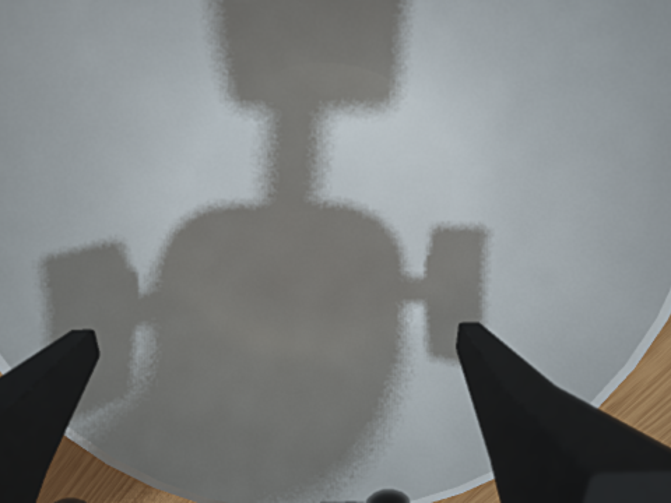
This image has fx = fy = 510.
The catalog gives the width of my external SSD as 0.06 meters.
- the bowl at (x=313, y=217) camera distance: 0.155 meters
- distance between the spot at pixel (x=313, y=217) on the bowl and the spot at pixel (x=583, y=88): 0.079 meters
